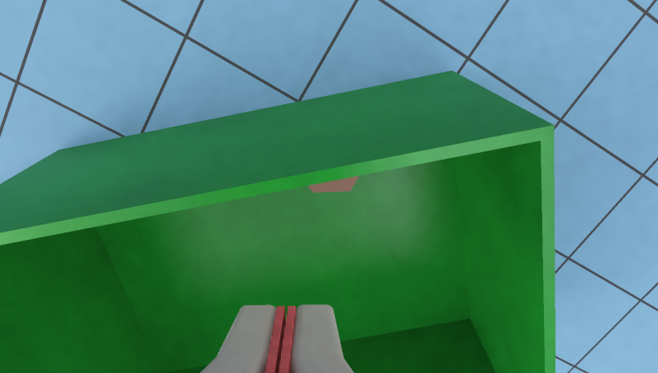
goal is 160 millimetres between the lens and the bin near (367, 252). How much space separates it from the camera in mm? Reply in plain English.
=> The depth is 206 millimetres.
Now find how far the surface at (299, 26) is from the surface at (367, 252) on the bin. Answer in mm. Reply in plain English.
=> The distance is about 100 millimetres.
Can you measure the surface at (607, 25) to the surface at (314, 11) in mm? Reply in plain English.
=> Approximately 112 millimetres.
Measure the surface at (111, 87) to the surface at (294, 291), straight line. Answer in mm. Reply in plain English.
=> About 116 millimetres apart.
